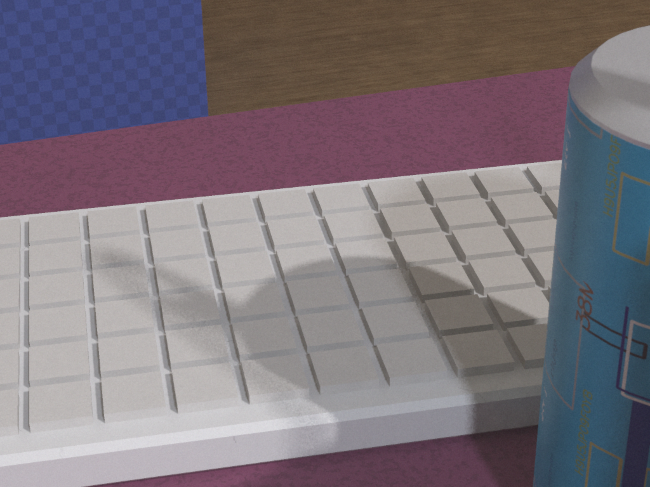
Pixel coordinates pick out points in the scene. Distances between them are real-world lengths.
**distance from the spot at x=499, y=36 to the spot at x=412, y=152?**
about 2.254 m

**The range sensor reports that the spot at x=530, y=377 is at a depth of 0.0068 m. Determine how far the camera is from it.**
Roughly 0.354 m. The 0.0068 m figure must have the wrong number or unit.

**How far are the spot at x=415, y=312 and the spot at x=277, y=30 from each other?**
about 2.419 m

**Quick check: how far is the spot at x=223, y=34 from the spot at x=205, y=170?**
about 2.278 m

